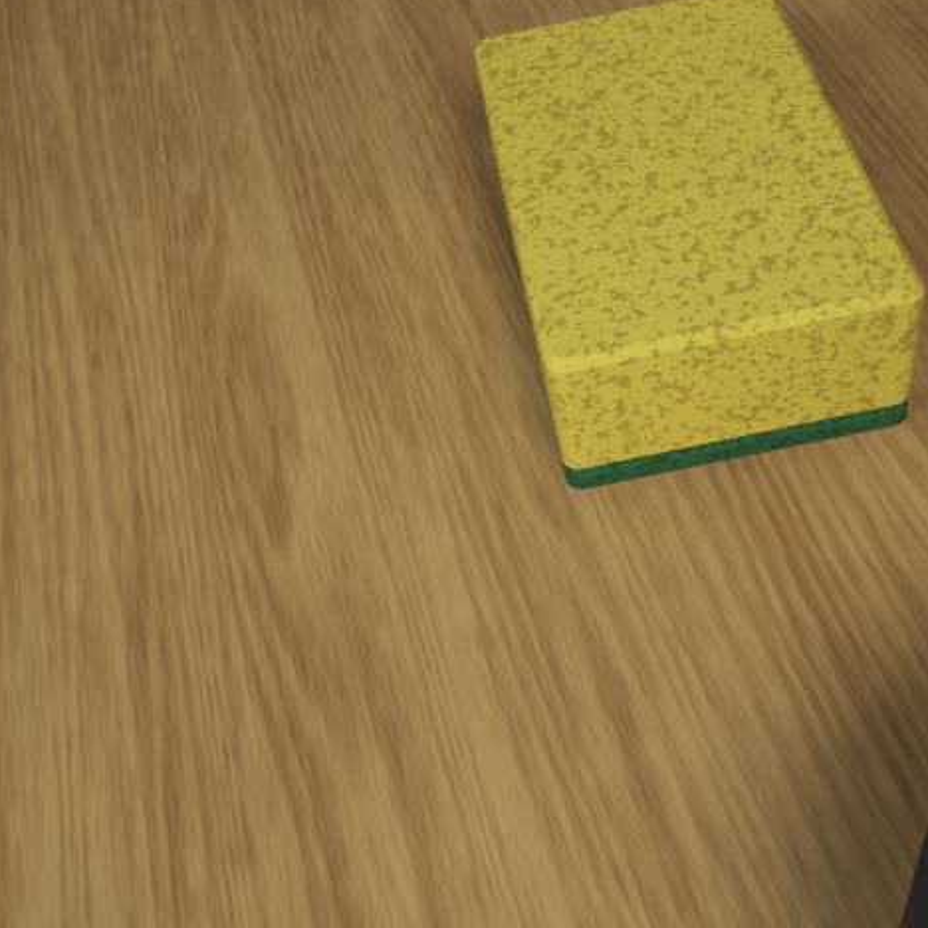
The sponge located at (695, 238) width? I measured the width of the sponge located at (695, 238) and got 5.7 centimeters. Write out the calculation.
Actual span = 5.7 cm (given)
There's nothing to calculate: the width is 5.7 cm.
